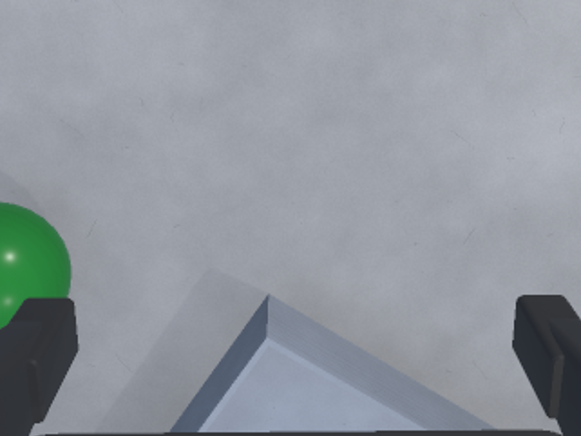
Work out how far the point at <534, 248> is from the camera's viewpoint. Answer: 33.3 cm
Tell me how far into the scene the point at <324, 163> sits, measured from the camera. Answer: 31.9 cm
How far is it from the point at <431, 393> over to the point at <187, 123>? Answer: 16 cm
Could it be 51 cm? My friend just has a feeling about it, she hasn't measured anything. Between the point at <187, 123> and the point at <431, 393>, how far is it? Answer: 16 cm
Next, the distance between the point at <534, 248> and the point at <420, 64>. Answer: 9.4 cm
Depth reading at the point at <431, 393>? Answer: 35.4 cm
